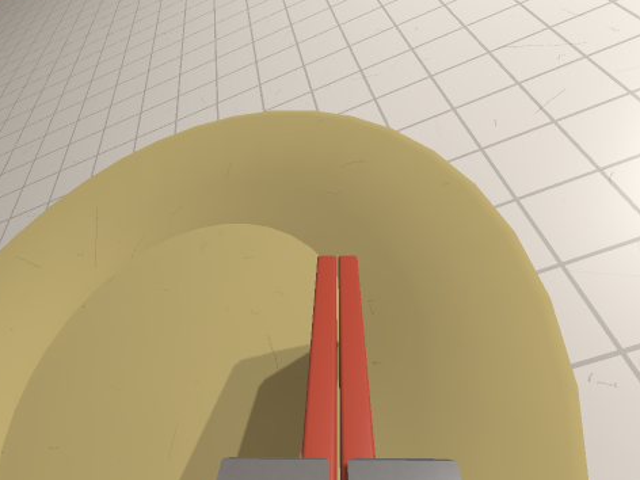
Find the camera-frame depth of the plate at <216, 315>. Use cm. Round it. 14
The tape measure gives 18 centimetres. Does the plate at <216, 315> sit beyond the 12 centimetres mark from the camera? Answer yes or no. yes
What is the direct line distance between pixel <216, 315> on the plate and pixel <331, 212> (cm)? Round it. 7
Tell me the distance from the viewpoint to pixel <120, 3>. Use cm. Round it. 53
